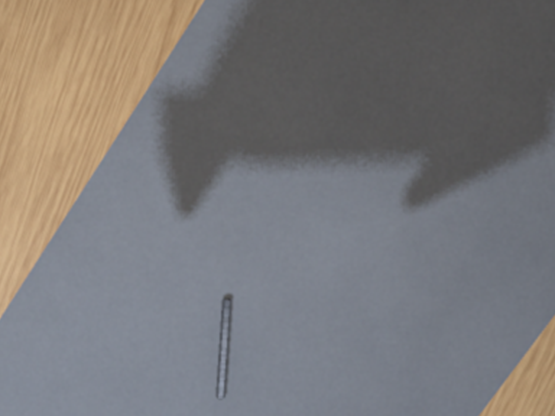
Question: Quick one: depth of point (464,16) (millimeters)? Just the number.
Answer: 252

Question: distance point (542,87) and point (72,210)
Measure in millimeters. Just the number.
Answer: 218

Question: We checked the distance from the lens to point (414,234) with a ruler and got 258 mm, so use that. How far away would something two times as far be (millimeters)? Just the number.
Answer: 516

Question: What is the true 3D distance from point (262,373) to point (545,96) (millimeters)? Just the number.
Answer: 180

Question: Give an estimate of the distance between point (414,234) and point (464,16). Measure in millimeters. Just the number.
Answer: 98

